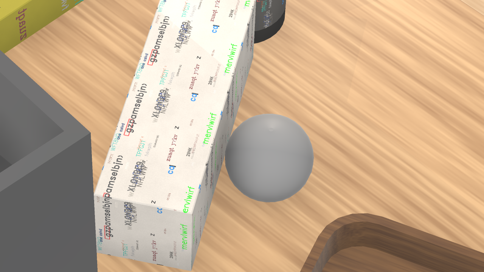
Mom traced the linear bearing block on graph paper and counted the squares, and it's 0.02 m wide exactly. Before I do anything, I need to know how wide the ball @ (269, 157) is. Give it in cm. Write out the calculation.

Distance from the camera ≈ 143.4 cm
Edges: (225, 157), (313, 157)
Apparent size = 313 - 225 = 88 px
Focal length ≈ 1930 px
Actual size = distance from the camera * apparent size / focal length = 143.4 * 88 / 1930 = 6.5 cm
